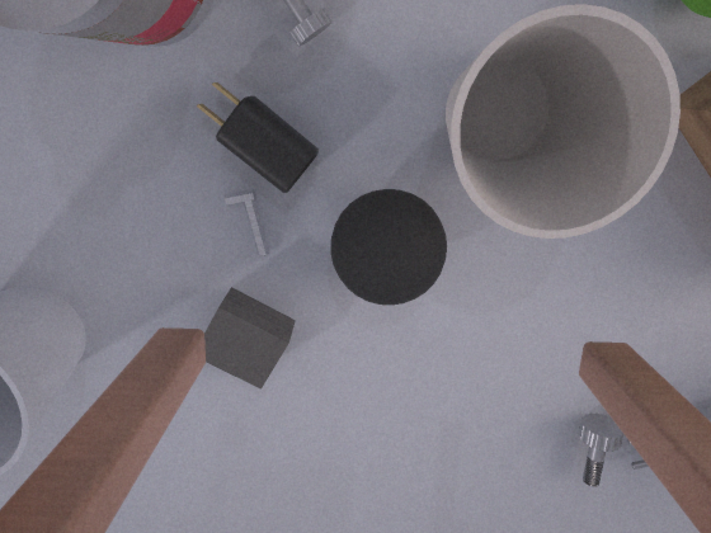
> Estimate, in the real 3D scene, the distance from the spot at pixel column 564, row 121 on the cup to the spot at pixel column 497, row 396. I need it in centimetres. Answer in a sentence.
Measured point to point, the spot at pixel column 564, row 121 on the cup and the spot at pixel column 497, row 396 are 16.6 cm apart.
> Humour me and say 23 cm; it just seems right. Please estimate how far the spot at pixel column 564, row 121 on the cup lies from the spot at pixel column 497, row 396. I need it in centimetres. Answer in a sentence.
A string stretched from the spot at pixel column 564, row 121 on the cup to the spot at pixel column 497, row 396 would measure 16.6 cm.
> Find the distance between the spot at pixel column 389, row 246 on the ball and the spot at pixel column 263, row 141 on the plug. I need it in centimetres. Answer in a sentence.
Measured point to point, the spot at pixel column 389, row 246 on the ball and the spot at pixel column 263, row 141 on the plug are 7.7 cm apart.
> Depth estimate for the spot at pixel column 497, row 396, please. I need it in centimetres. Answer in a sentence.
The depth of the spot at pixel column 497, row 396 is 32.2 cm.
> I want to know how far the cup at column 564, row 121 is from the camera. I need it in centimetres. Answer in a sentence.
The camera sees the cup at column 564, row 121 at a depth of 24.6 cm.
